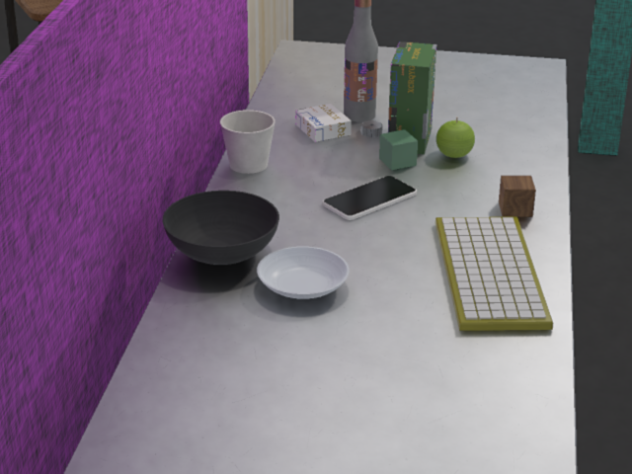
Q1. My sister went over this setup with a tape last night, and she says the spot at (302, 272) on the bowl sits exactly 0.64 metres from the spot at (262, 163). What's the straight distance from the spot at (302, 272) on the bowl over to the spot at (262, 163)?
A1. 0.64 metres

